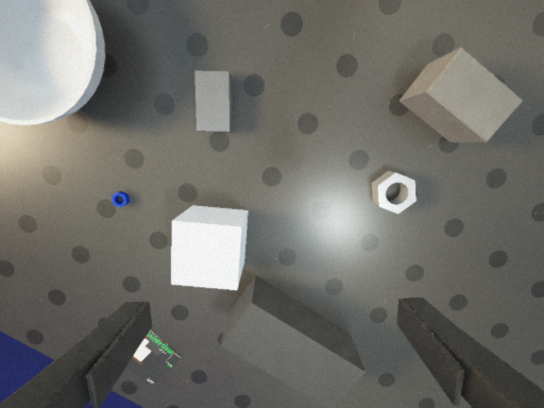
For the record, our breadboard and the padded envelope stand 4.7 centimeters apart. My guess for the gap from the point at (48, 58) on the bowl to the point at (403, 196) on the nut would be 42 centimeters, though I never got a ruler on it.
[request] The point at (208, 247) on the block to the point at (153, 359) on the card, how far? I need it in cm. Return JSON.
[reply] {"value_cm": 18}
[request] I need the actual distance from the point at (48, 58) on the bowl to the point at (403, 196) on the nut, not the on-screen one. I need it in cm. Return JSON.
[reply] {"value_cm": 33.2}
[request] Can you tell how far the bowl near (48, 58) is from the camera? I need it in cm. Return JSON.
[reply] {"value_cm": 23.7}
